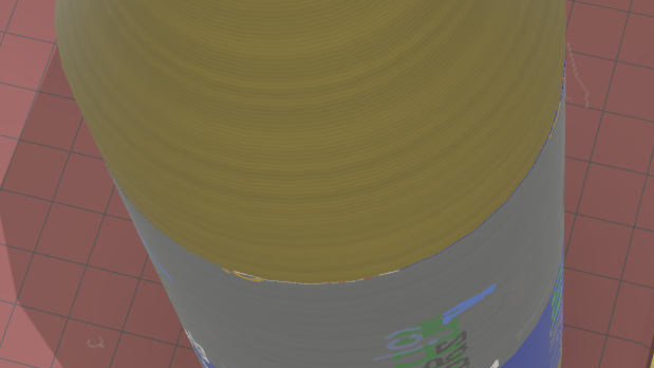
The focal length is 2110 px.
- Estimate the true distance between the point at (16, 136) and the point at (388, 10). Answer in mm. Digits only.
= 209
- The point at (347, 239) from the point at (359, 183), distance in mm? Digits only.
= 12
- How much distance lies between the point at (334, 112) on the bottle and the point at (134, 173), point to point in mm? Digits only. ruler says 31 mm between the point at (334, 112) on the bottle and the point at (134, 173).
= 31
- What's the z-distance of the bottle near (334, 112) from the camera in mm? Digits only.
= 245
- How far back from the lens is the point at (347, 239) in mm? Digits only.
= 262
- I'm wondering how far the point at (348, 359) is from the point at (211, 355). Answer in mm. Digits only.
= 35
